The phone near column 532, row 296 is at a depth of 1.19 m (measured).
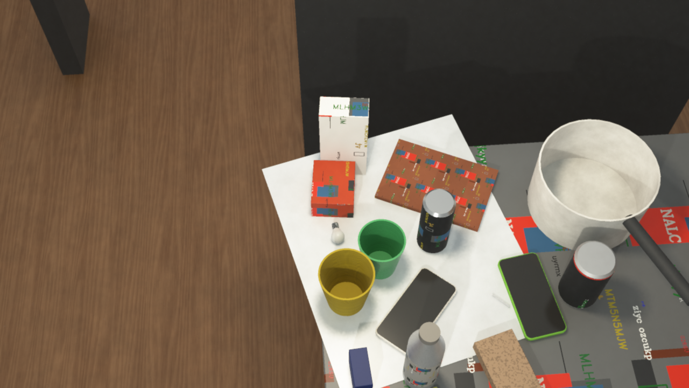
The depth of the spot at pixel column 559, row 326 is 1.17 m.
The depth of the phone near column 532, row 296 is 1.19 m.
